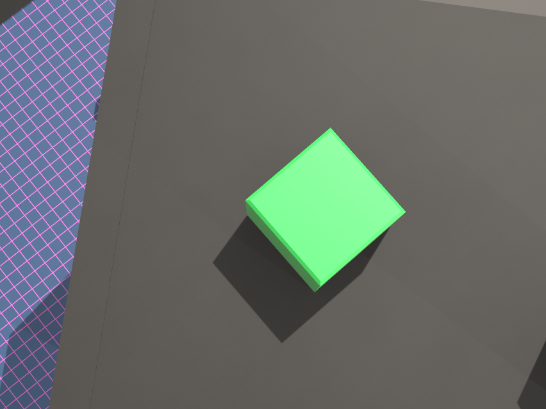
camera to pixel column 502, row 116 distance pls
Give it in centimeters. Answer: 35.7 cm
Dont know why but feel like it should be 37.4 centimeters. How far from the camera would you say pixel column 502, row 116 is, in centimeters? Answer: 35.7 cm
